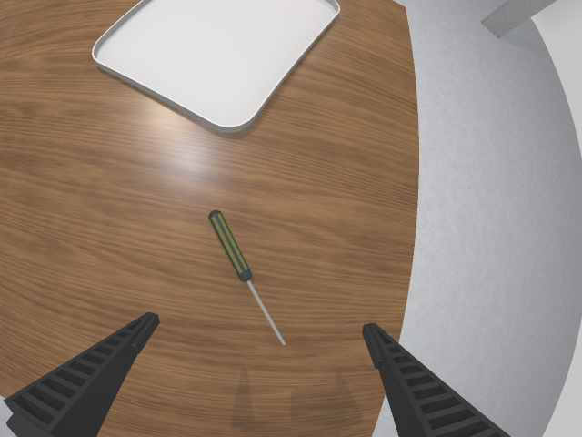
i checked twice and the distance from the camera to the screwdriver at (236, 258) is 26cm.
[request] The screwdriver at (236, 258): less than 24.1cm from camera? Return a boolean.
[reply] false
